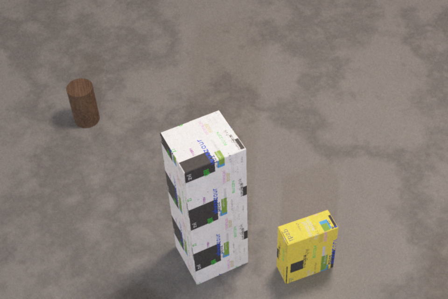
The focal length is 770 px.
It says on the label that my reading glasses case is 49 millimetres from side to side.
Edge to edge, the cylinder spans 38 millimetres.
